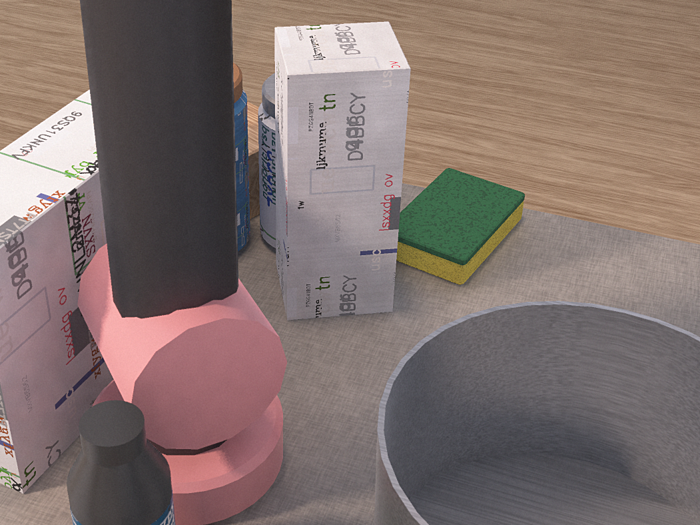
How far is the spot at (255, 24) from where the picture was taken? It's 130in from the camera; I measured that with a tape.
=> Depth: 130in.
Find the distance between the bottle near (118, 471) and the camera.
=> The camera is 20.8in from the bottle near (118, 471).
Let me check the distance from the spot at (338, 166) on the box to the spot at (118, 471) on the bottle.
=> Straight line: 10.6in.
